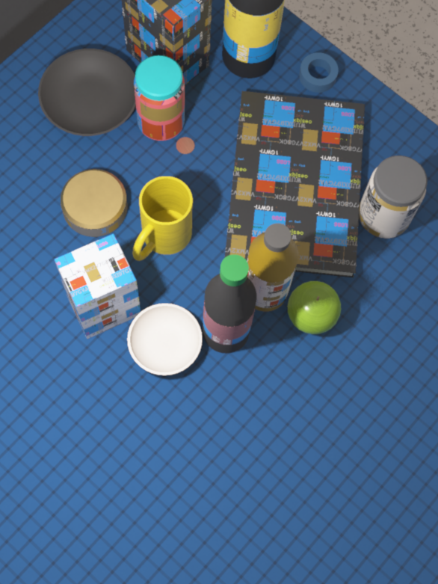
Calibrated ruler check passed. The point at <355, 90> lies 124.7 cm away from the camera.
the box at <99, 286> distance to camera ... 102.6 cm
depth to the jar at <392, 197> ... 108.8 cm
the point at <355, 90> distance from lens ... 124.7 cm
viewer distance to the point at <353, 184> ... 118.7 cm
